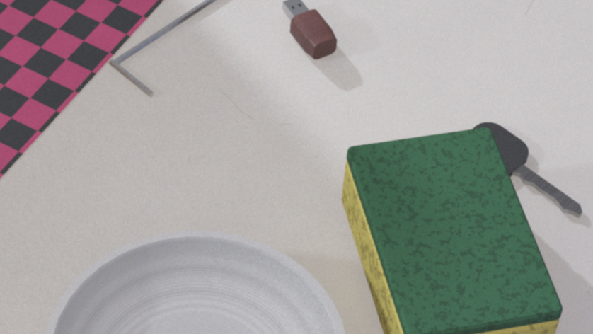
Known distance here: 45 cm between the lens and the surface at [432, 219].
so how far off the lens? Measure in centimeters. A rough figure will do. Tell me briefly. That's 45 cm.
